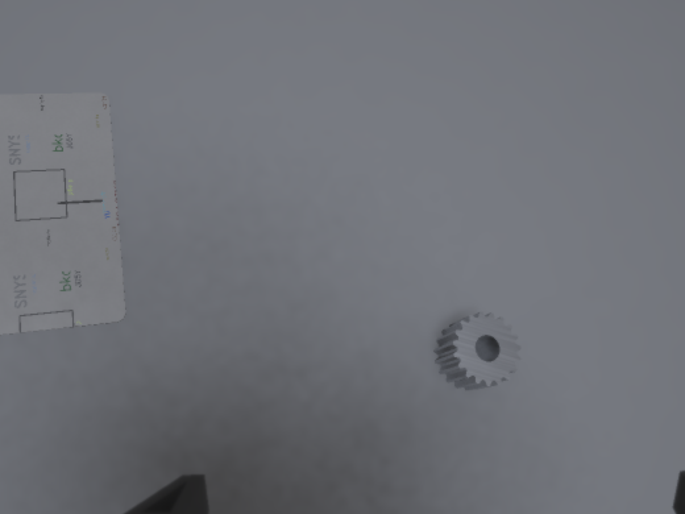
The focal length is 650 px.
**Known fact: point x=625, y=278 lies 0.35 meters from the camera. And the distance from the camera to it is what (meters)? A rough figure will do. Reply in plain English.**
That's 0.35 meters.

